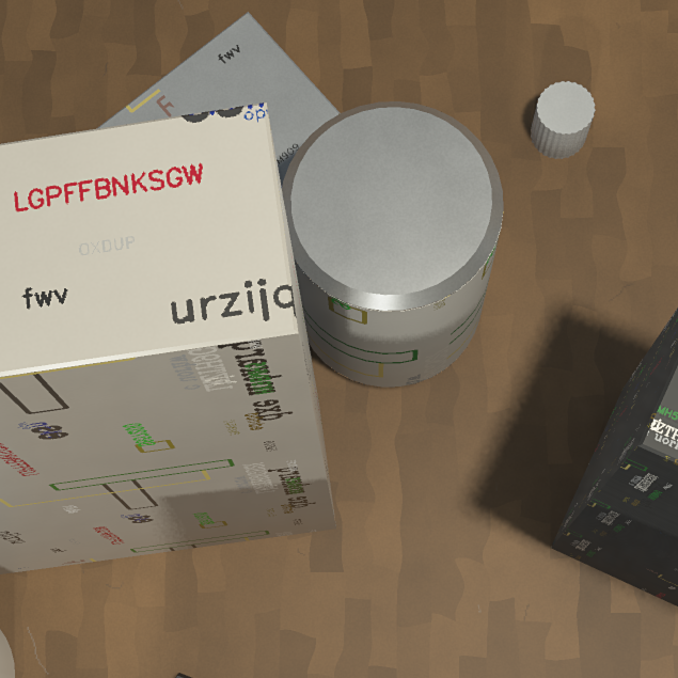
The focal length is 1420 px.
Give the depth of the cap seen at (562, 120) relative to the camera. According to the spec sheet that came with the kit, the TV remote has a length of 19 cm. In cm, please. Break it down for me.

Actual span ≈ 3.0 cm
Edge pixels: (553, 157), (572, 82)
Span in the image = √((572 − 553)² + (157 − 82)²) = 77 px
Depth = focal length × actual span / span in the image = 1420 × 3.0 / 77 = 55.3 cm
